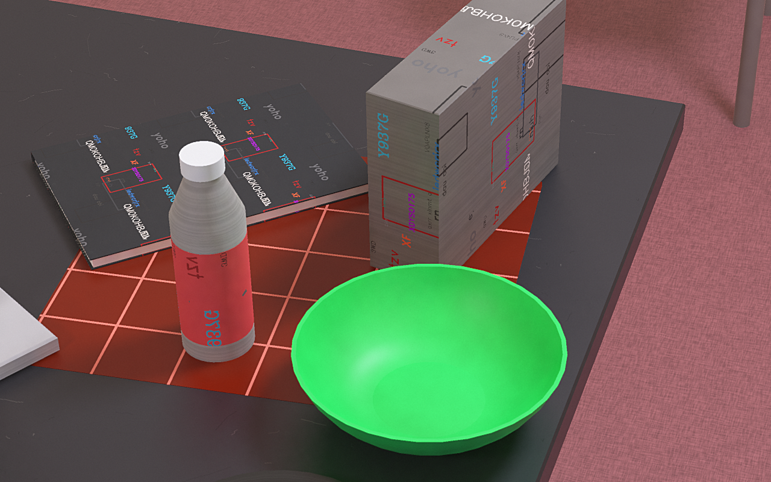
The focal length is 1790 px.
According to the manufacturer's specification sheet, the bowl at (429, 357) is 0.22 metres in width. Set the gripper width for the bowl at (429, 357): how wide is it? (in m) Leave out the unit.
0.22
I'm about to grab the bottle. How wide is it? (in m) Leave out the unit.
0.06
